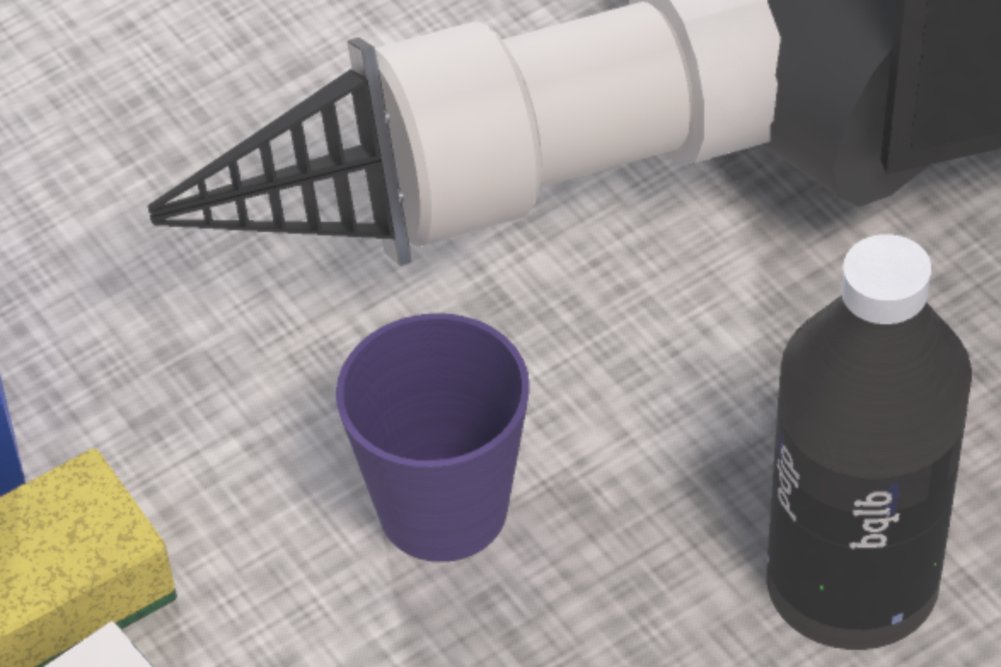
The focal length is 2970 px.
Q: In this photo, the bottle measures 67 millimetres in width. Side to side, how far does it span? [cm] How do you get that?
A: Physical size ≈ 6.7 cm (your figure)
No estimate is needed, so the answer is 6.7 cm.
